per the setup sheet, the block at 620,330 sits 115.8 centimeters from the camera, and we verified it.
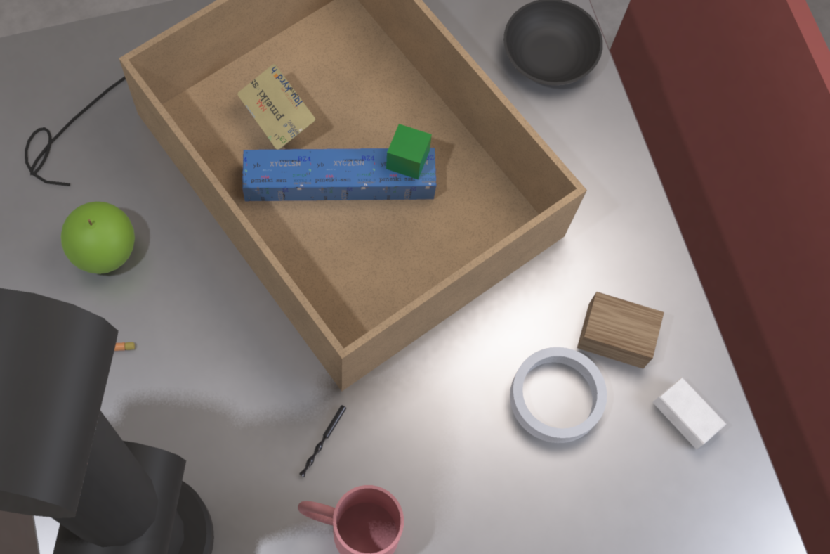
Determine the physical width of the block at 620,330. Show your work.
Distance ≈ 115.8 cm (from the question)
Edges: (584, 319), (656, 341)
Size in the image = √((656 - 584)² + (341 - 319)²) = 75 px
Focal length ≈ 1130 px
Real size = distance × size in the image / focal length = 115.8 × 75 / 1130 = 7.7 cm
